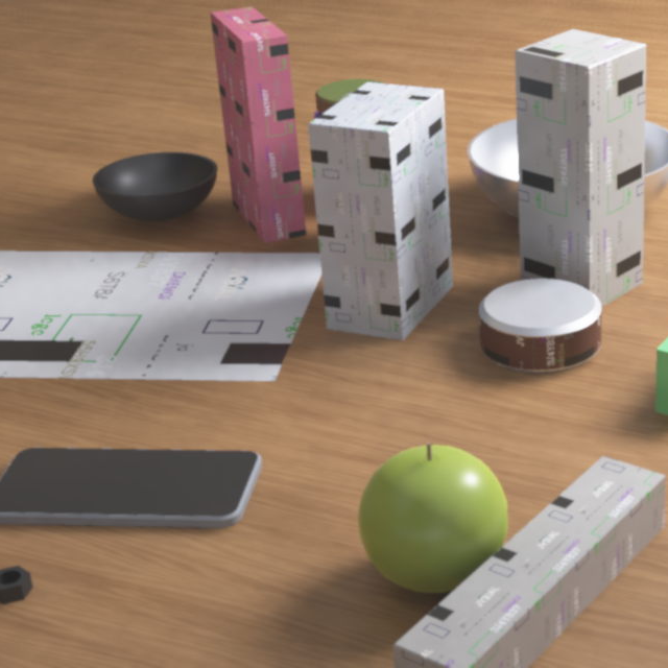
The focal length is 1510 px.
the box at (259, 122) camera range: 119.2 centimeters.
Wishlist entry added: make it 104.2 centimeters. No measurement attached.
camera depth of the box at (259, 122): 119.2 centimeters.
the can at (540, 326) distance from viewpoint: 101.4 centimeters.
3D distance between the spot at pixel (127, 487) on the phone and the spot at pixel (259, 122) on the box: 39 centimeters.
